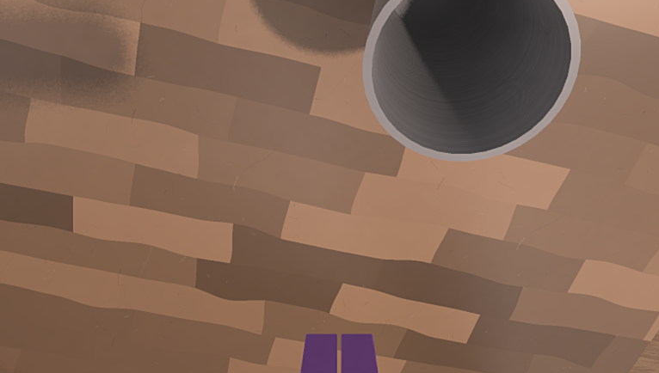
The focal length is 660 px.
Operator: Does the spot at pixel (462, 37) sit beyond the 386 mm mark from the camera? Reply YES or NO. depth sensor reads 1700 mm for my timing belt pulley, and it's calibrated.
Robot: NO
